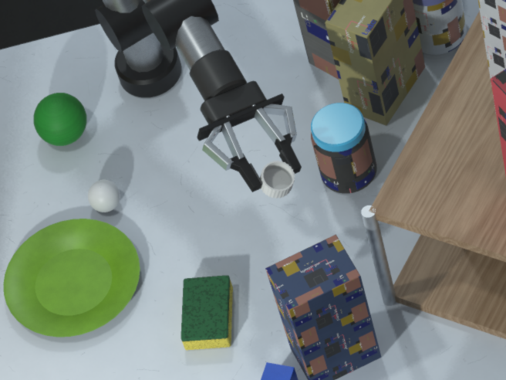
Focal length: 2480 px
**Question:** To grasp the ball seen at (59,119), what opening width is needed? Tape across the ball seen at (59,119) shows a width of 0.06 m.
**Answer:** 0.06 m

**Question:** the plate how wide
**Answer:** 0.16 m

